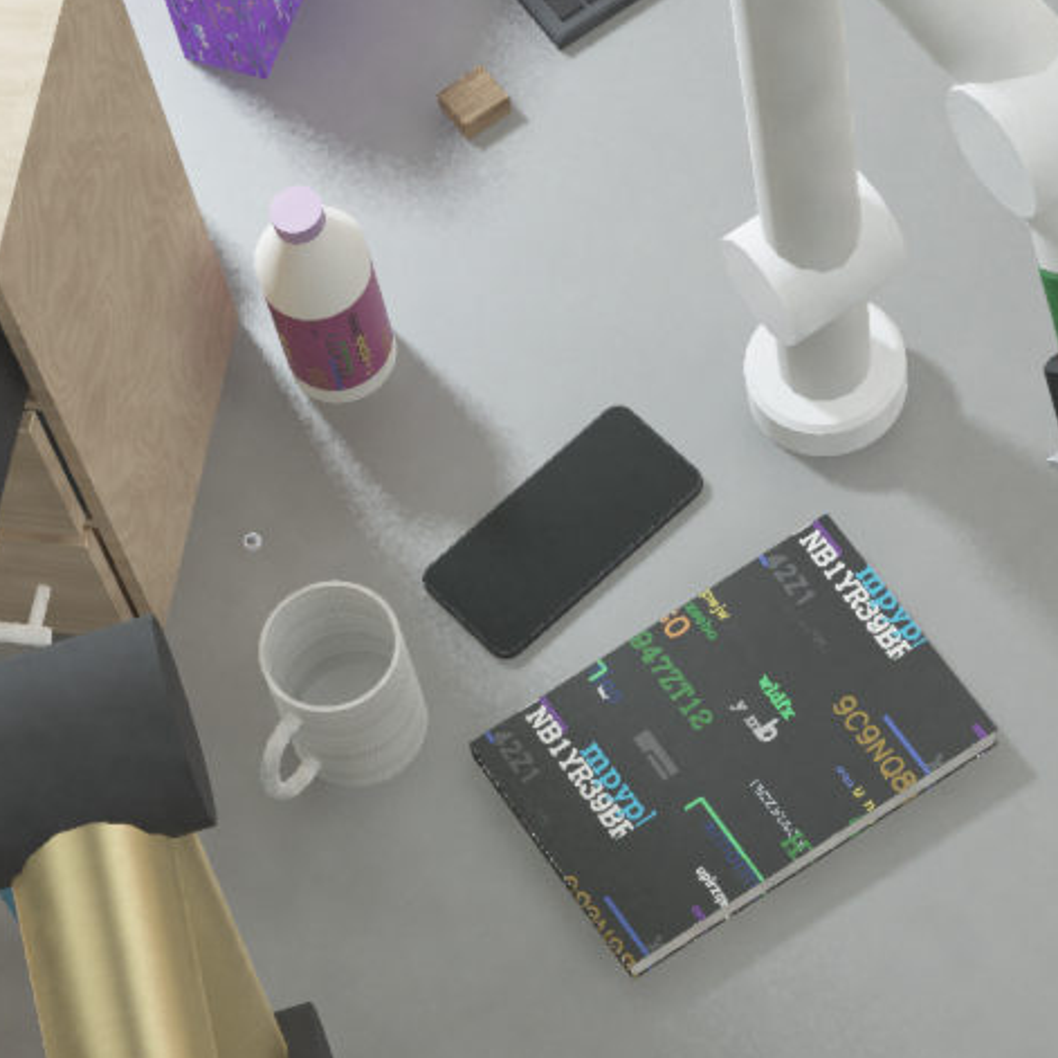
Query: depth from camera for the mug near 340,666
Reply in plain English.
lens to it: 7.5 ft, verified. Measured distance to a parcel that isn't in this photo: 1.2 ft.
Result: Seen from the camera, the mug near 340,666 lies at a depth of 7.5 ft.
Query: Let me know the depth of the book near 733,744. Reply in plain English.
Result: The book near 733,744 is at a depth of 7.2 ft.
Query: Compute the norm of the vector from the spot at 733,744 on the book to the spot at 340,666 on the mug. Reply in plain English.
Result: The distance from the spot at 733,744 on the book to the spot at 340,666 on the mug is 0.8 ft.
